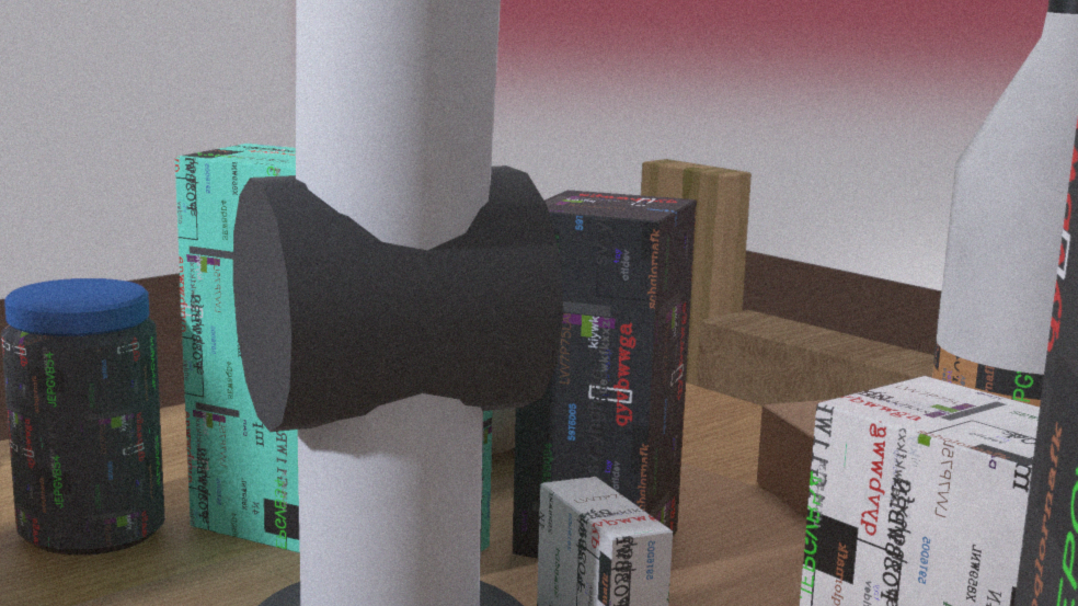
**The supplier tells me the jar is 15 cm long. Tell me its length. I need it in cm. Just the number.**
15

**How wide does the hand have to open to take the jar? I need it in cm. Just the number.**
7.9

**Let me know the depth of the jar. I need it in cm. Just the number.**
80.8

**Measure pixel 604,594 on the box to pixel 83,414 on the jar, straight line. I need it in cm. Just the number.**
30.6

